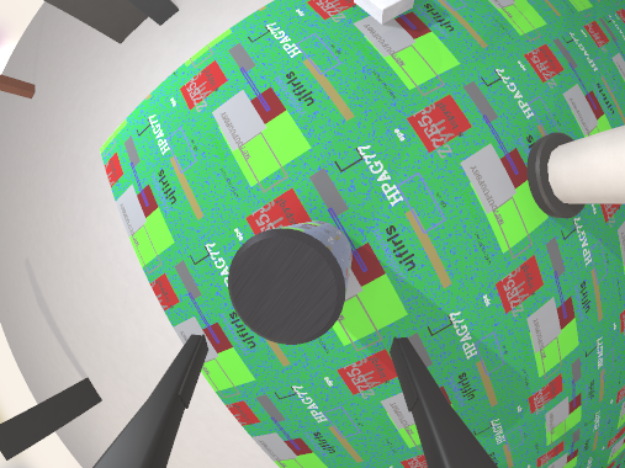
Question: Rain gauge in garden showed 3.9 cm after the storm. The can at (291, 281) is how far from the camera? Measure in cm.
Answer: approx. 13.7 cm

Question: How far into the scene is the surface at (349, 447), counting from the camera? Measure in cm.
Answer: approx. 27.1 cm

